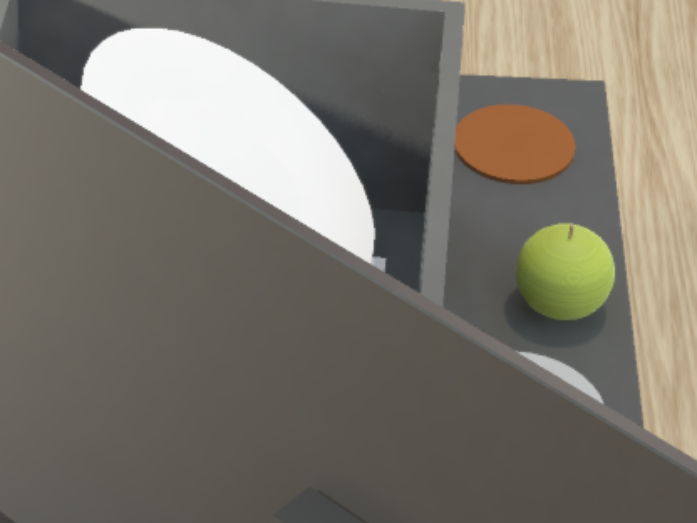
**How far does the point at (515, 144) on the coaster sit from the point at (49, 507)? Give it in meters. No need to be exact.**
0.58 m

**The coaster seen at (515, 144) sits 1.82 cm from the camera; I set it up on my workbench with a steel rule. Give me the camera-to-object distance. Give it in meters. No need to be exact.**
That 1.82 cm doesn't fit this picture. I'd estimate 1.82 m.

